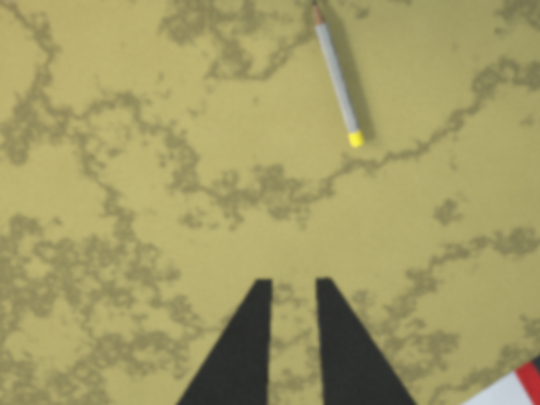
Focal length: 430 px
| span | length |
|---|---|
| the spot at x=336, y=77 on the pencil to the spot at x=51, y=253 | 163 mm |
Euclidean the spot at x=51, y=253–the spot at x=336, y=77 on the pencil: 163 mm
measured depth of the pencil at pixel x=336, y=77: 173 mm
